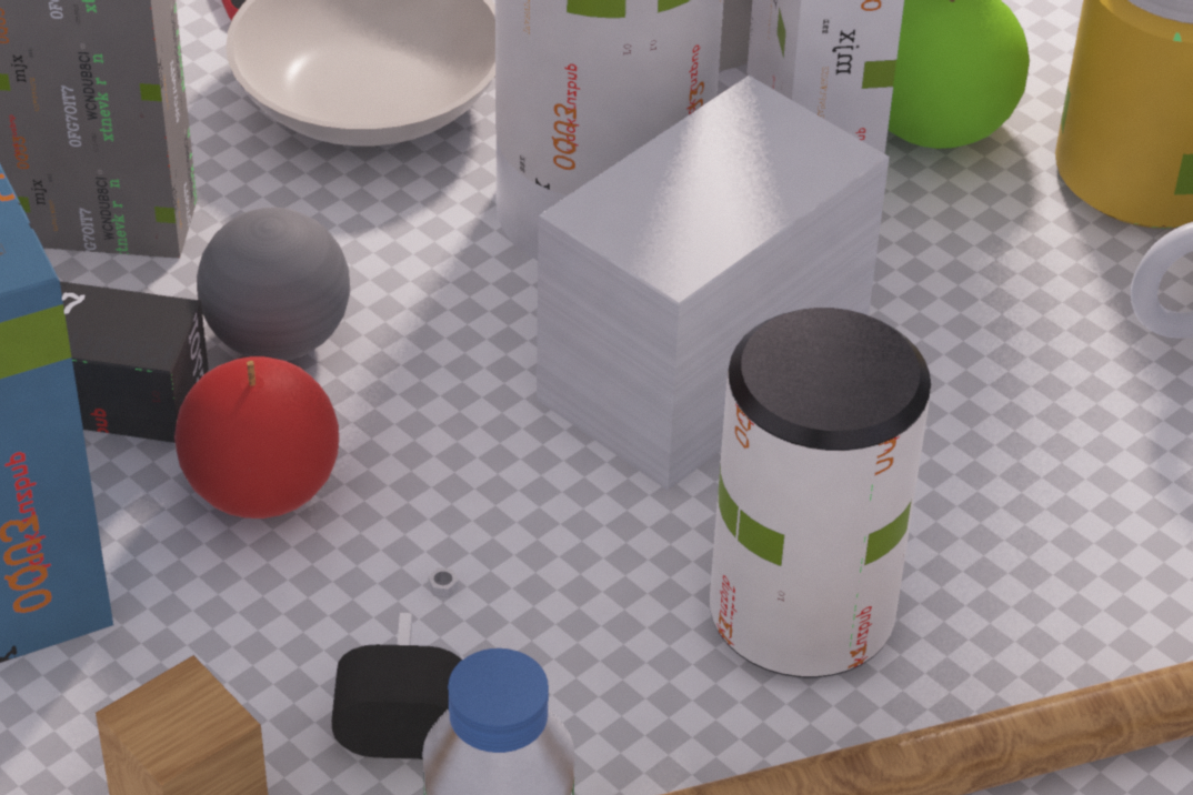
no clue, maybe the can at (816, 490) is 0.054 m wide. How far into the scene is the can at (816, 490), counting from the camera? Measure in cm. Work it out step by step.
Actual size ≈ 6.5 cm
Edge pixels: (718, 480), (912, 504)
Size in pixels = √((912 - 718)² + (504 - 480)²) = 195 px
Focal length ≈ 2760 px
Distance = focal length × actual size / size in pixels = 2760 × 6.5 / 195 = 92.0 cm
